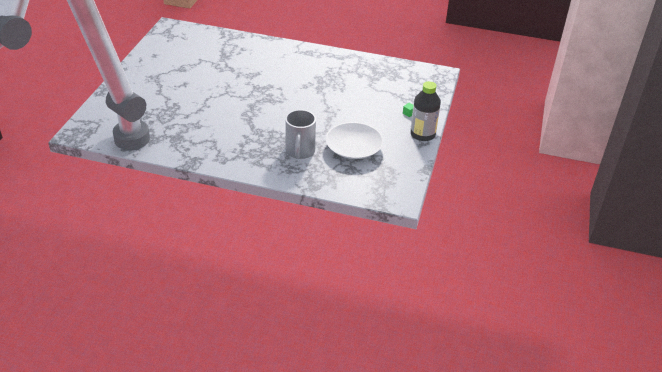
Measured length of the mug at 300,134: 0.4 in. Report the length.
About 0.4 feet, going by the photo. Is 0.4 in a typo?
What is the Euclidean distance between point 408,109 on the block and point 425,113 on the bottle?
0.4 feet.
